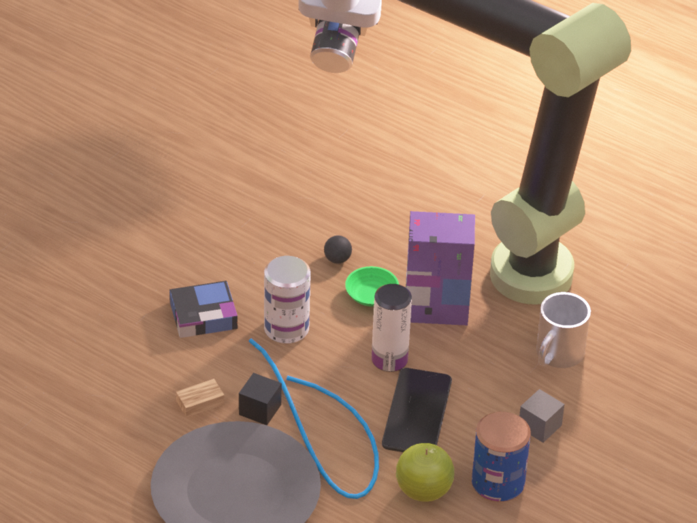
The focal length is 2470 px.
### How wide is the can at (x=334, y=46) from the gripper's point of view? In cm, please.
7

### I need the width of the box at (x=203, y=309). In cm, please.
9

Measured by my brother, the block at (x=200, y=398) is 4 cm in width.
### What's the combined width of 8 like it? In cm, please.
32

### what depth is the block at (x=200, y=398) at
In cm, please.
350

